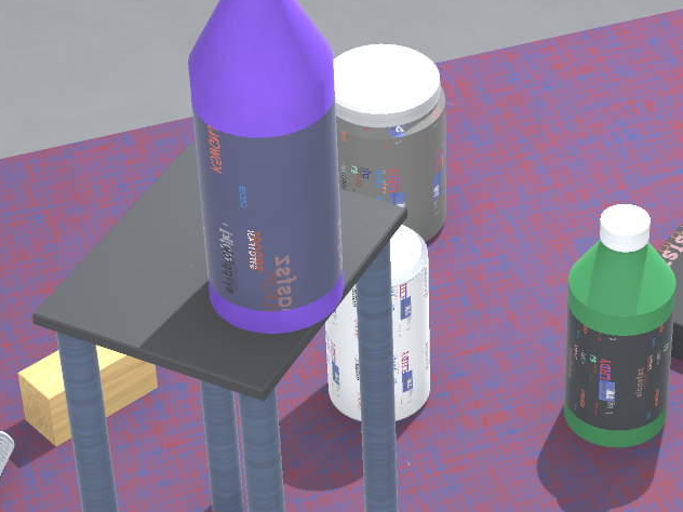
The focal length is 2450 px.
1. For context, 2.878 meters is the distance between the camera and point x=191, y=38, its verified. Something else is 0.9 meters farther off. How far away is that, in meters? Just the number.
3.778
